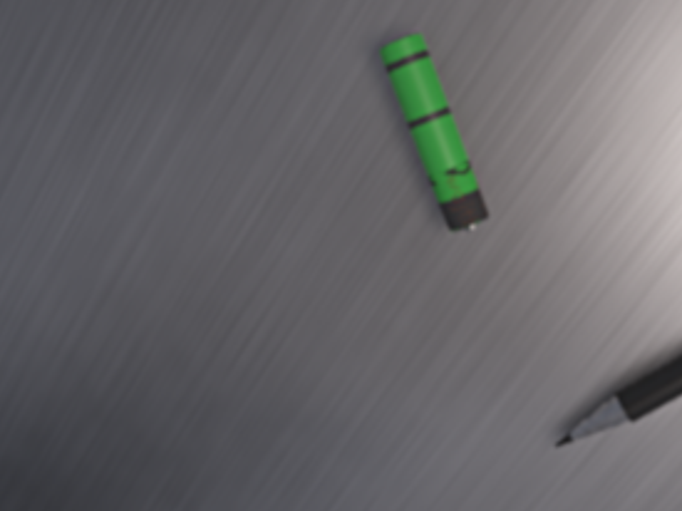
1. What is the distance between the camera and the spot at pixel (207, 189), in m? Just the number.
0.22
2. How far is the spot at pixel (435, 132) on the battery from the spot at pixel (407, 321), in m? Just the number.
0.049
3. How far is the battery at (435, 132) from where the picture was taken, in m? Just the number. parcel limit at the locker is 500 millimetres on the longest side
0.196
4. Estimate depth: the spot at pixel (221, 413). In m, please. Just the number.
0.232
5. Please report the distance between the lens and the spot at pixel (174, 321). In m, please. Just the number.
0.229
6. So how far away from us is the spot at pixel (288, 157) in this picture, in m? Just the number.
0.215
